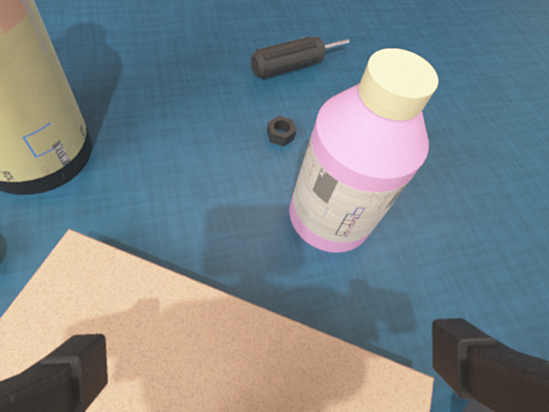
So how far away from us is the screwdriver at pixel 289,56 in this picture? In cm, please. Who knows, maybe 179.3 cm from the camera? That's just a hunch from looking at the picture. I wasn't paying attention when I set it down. The screwdriver at pixel 289,56 sits about 31.4 cm away.
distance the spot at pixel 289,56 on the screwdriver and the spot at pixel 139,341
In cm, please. I get 24 cm.
